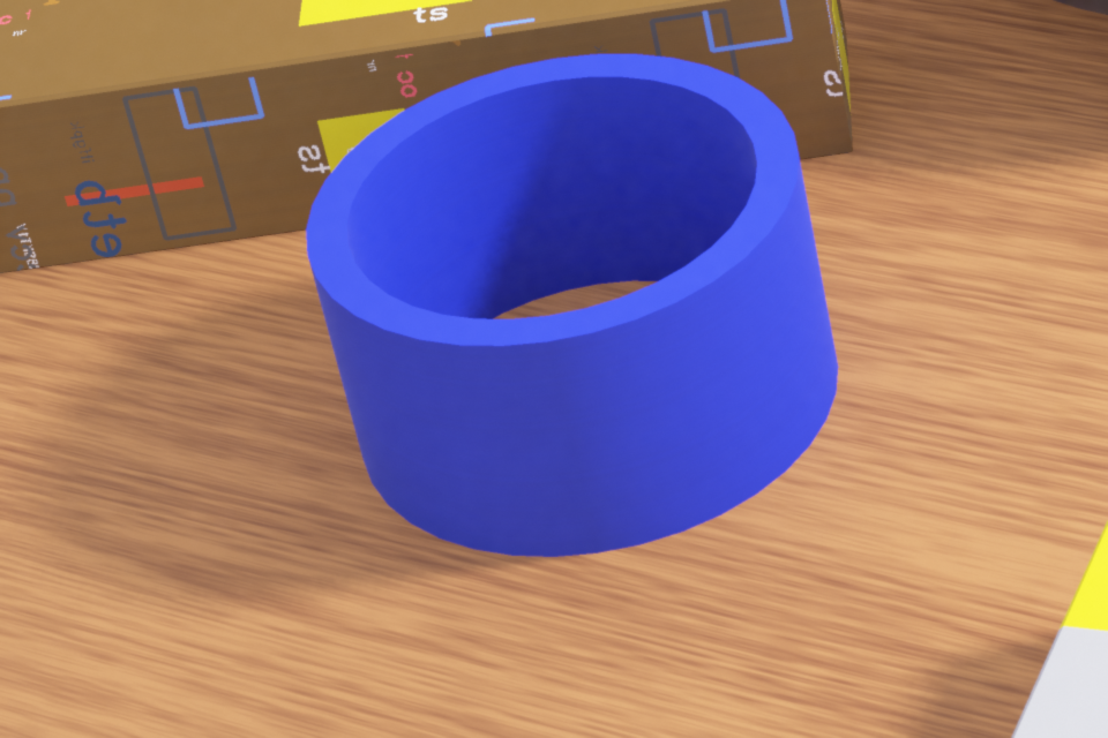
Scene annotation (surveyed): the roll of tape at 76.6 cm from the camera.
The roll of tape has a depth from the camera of 76.6 cm.
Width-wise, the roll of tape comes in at 8.9 cm.
